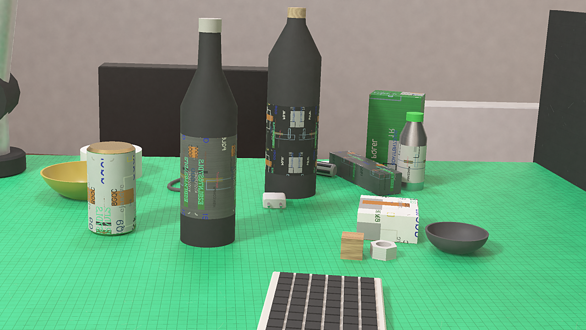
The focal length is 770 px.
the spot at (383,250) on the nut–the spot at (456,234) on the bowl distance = 0.144 m
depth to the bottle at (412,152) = 1.352 m
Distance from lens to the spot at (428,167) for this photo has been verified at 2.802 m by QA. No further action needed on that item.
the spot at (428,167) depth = 2.802 m
